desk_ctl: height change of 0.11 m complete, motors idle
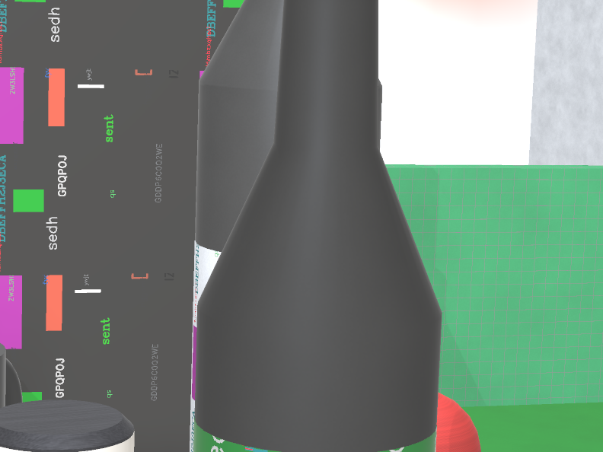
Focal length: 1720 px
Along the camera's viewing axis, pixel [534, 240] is 1.3 m out.
